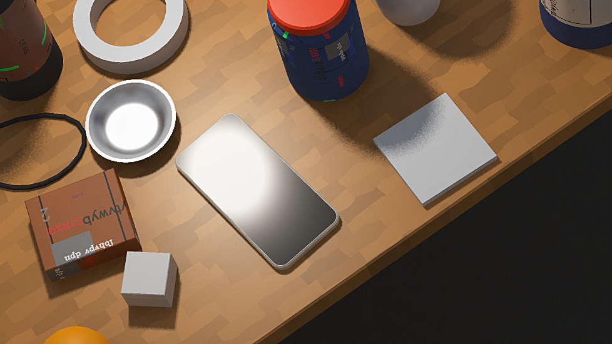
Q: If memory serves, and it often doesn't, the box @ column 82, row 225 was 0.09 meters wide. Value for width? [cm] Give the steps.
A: Distance: about 165.9 cm
Endpoints: (36, 242), (128, 207)
Size in pixels = sqrt((128 - 36)^2 + (242 - 207)^2) = 98 px
Focal length: about 1820 px
True size = distance * size in pixels / focal length = 165.9 * 98 / 1820 = 8.9 cm
